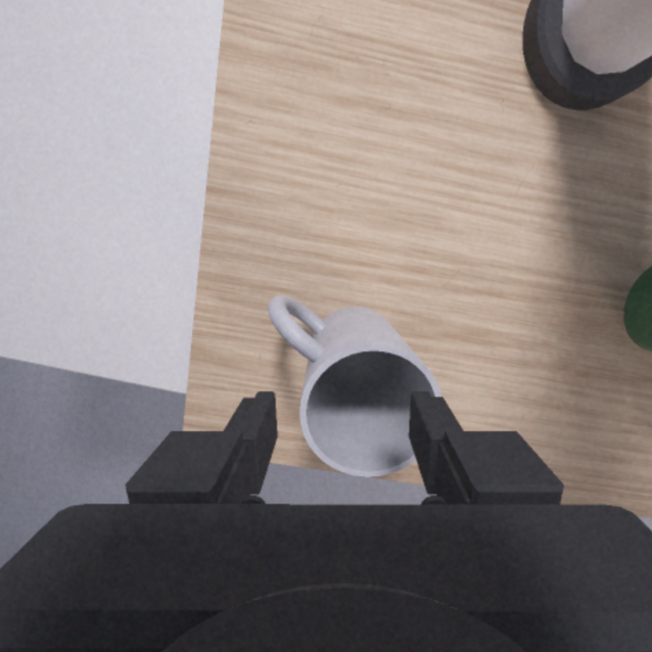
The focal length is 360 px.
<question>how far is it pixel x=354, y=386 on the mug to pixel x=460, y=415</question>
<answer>91 millimeters</answer>
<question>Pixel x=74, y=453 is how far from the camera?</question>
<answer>1069 millimeters</answer>
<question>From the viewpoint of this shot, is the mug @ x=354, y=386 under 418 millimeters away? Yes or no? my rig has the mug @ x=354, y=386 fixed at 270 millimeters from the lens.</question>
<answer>yes</answer>
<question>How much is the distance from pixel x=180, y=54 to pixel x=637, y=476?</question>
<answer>463 millimeters</answer>
